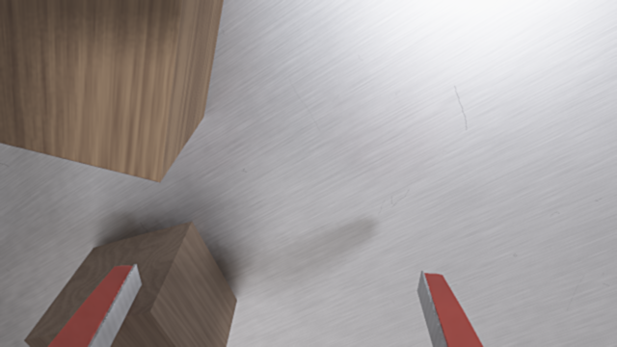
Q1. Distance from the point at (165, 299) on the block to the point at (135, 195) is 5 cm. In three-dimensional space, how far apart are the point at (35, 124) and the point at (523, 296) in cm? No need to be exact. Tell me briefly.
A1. Straight line: 21 cm.

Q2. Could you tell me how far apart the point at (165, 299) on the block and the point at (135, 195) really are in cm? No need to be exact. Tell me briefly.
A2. You said it's 5 cm.

